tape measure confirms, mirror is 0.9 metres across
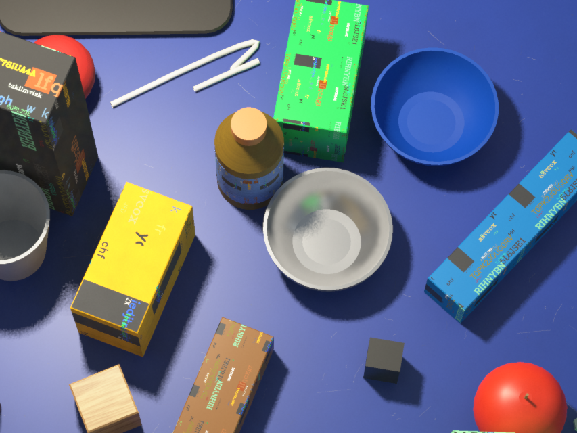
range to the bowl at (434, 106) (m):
1.7
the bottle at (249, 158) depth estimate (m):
1.6
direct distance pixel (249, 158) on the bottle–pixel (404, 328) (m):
0.2
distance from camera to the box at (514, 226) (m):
1.6
